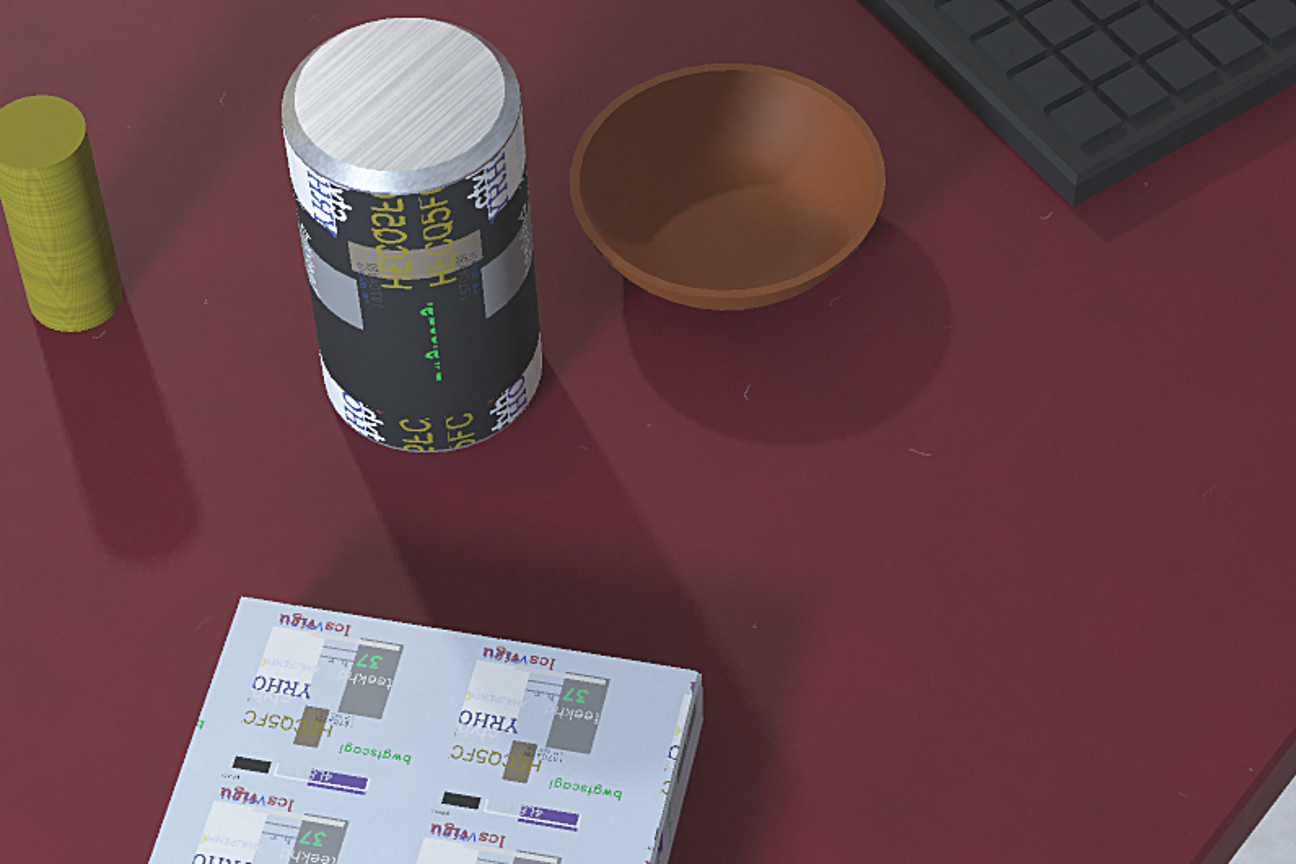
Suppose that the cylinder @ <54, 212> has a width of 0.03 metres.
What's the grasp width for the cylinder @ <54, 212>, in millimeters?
30
